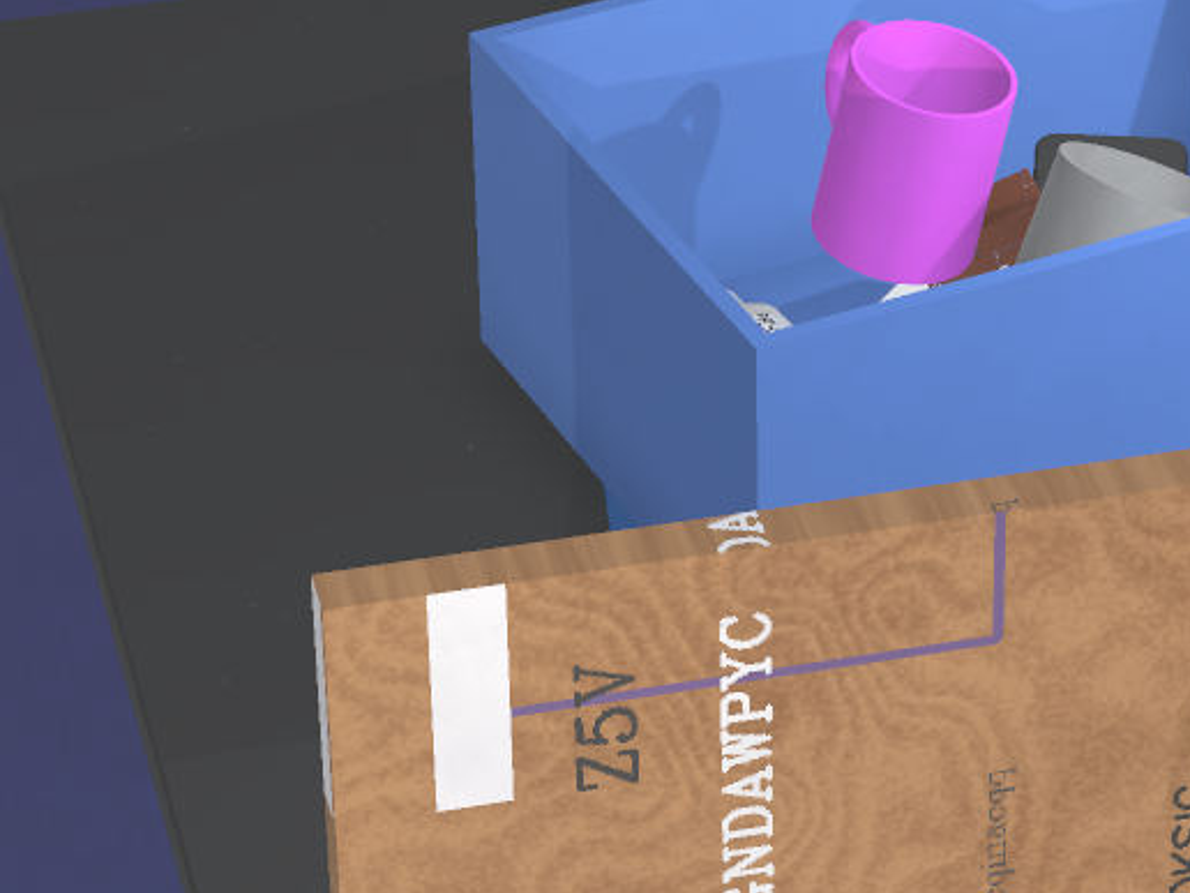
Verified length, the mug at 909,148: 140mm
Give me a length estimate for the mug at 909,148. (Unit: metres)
0.14 meters
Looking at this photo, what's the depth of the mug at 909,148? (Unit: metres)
roughly 3.18 meters
